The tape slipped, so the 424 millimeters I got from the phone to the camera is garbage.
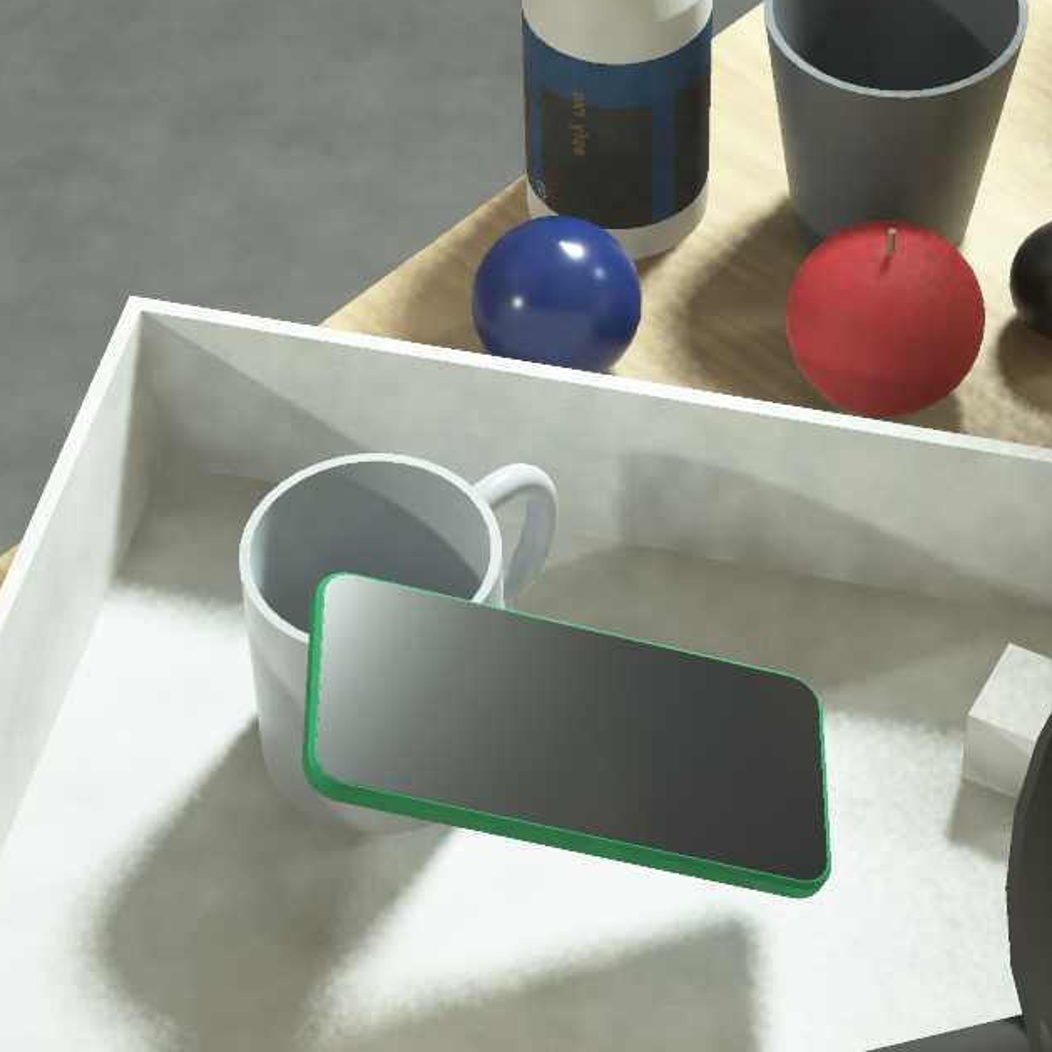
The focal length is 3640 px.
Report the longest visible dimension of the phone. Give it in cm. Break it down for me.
Distance ≈ 101.5 cm
Endpoints: (307, 679), (827, 790)
Span in the image = √((827 - 307)² + (790 - 679)²) = 532 px
Physical span = distance × span in the image / focal length = 101.5 × 532 / 3640 = 14.8 cm
